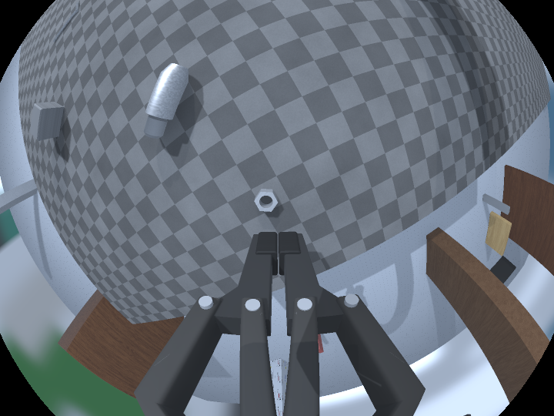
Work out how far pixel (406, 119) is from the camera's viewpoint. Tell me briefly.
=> The distance between the lens and pixel (406, 119) is 10.1 cm.
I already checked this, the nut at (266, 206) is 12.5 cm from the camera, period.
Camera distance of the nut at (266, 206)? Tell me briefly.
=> The nut at (266, 206) sits 12.5 cm from the camera.
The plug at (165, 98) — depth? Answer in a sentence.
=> The distance between the lens and the plug at (165, 98) is 8.4 cm.
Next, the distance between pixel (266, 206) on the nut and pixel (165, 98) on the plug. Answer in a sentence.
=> Measured in 3D, the distance from pixel (266, 206) on the nut to pixel (165, 98) on the plug is 9.4 cm.
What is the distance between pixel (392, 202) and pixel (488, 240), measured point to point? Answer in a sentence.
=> The direct distance between pixel (392, 202) and pixel (488, 240) works out to 209.1 cm.
